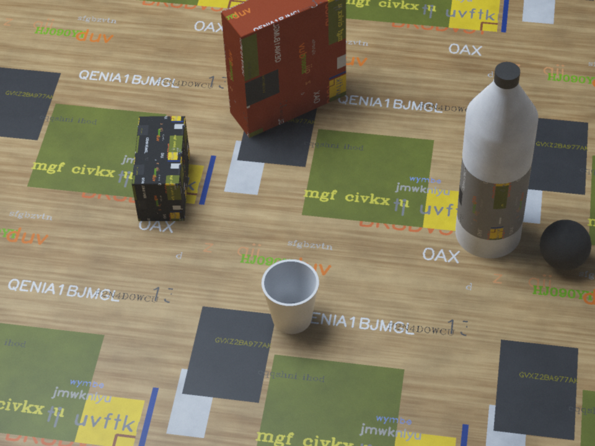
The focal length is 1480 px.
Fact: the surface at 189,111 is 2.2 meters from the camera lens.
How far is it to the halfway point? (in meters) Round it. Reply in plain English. Going by the figure you gave, it's 1.1 meters.
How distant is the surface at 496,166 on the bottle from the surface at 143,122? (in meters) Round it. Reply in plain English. Straight-line distance, the surface at 496,166 on the bottle to the surface at 143,122: 0.5 meters.
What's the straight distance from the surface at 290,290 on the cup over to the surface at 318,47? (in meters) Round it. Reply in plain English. The segment joining the surface at 290,290 on the cup and the surface at 318,47 has a length of 0.4 meters.
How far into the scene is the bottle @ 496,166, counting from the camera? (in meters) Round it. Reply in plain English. The camera is separated from the bottle @ 496,166 by 1.9 meters.
